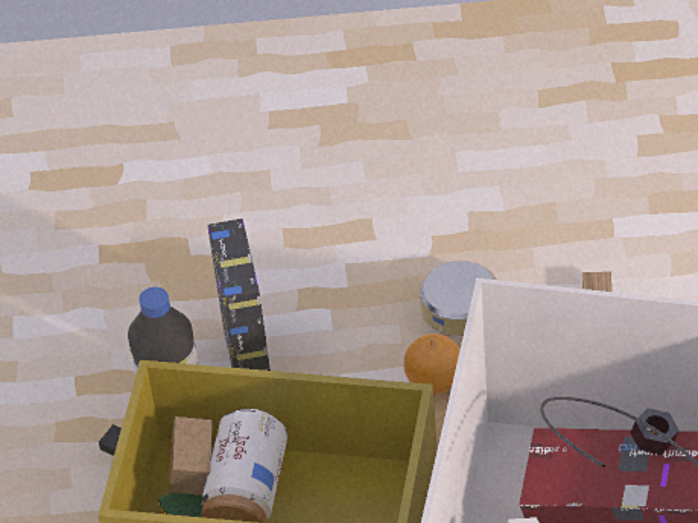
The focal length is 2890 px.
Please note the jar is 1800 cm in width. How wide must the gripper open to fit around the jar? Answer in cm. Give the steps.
1800 cm can't be right, so I'll go by the picture.
Depth ≈ 287.9 cm
Endpoints: (212, 459), (279, 474)
Size in pixels = √((279 − 212)² + (474 − 459)²) = 69 px
True size = depth × size in pixels / focal length = 287.9 × 69 / 2890 = 6.9 cm
